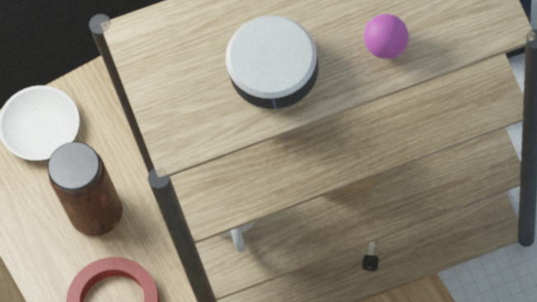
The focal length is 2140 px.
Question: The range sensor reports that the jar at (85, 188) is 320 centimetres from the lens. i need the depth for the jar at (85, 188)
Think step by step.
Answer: Depth ~ 320.0 cm (as stated)
No estimate is needed, so the answer is 320.0 cm.
